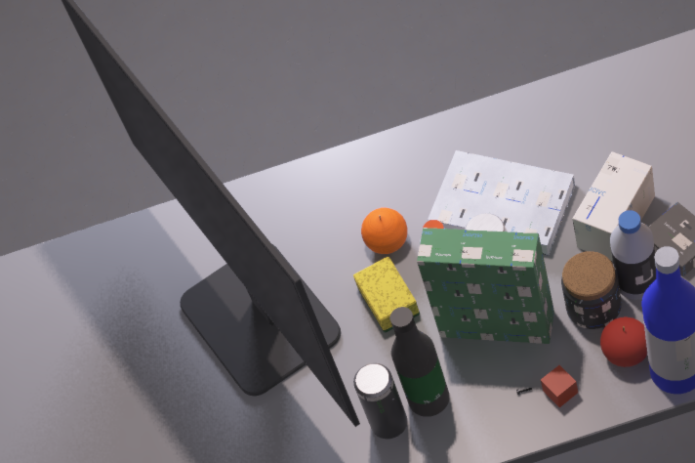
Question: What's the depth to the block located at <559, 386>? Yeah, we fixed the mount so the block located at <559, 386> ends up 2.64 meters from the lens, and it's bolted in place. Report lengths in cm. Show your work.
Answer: Distance from the camera ≈ 264.0 cm, as given
So the depth is 264.0 cm.
